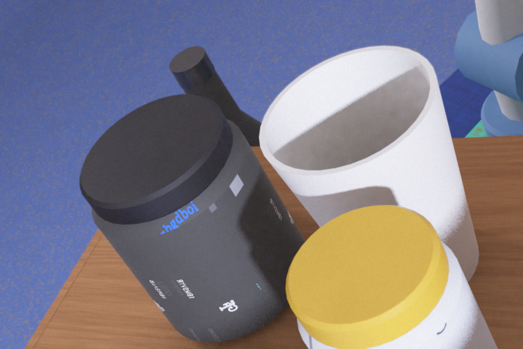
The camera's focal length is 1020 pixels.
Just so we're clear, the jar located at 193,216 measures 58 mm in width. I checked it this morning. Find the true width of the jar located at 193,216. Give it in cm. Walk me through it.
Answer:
Actual span ~ 5.8 cm (from the question)
So the width is 5.8 cm.
